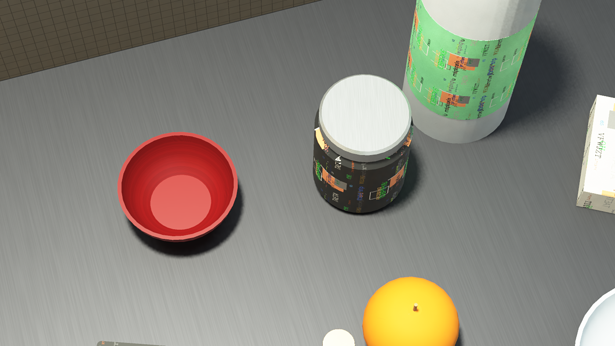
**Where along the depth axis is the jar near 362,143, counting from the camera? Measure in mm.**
908 millimetres

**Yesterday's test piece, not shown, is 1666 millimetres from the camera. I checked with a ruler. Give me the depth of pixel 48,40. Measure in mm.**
1415 millimetres

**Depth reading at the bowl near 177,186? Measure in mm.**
998 millimetres

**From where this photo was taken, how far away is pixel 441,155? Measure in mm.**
1019 millimetres

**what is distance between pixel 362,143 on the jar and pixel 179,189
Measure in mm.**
170 millimetres

